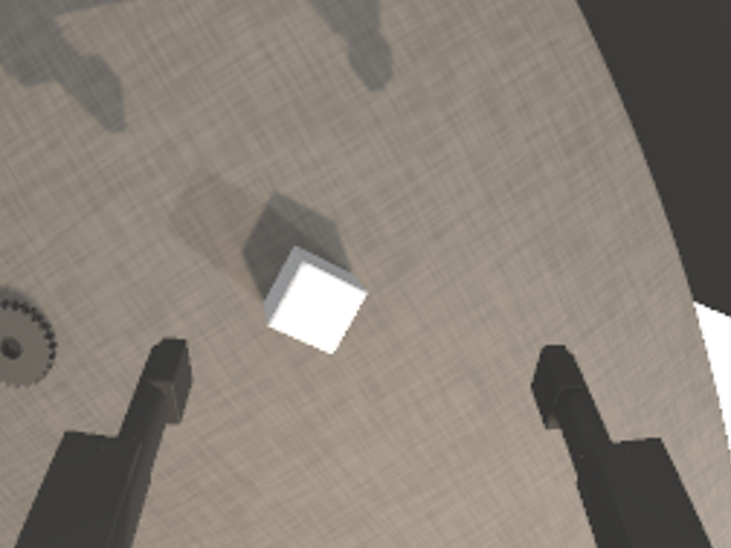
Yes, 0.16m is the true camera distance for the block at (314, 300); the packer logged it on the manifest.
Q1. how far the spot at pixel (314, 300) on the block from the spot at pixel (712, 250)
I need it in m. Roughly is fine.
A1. 0.6m

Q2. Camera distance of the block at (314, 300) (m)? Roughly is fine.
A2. 0.16m

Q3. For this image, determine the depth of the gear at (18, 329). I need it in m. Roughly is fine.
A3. 0.16m

